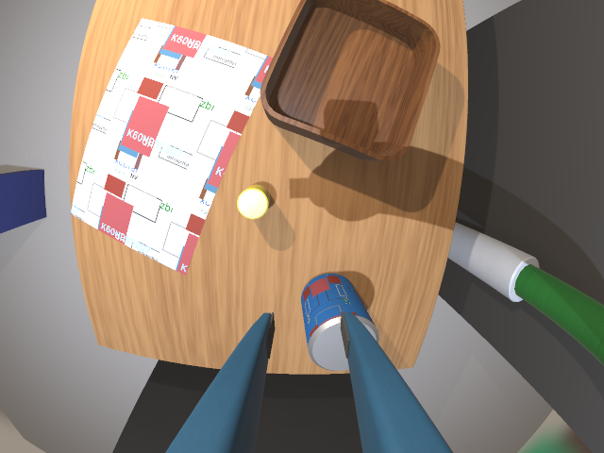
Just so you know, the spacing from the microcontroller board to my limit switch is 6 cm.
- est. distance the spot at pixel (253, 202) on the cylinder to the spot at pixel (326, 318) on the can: 14 cm.
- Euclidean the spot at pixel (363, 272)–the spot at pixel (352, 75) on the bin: 25 cm.
